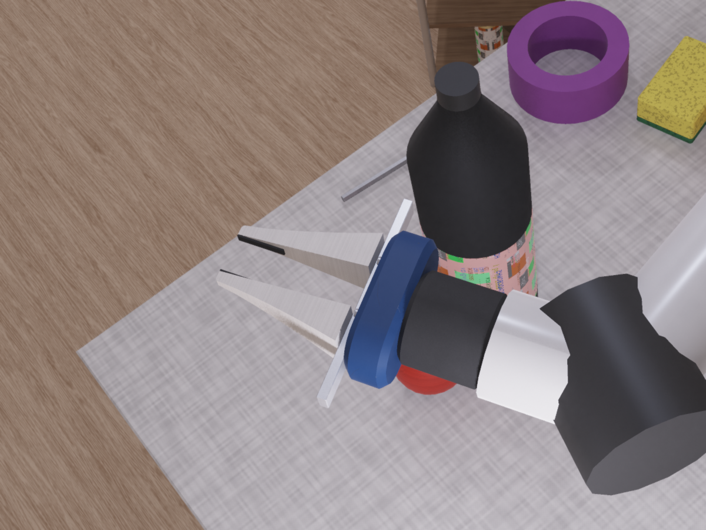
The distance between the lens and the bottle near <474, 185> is 81.8 cm.
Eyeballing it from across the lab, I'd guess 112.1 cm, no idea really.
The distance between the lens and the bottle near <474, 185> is 81.8 cm.
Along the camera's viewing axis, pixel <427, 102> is 117.8 cm out.
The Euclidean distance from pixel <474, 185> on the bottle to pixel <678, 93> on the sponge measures 36.3 cm.
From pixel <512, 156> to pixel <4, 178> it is 182.1 cm.
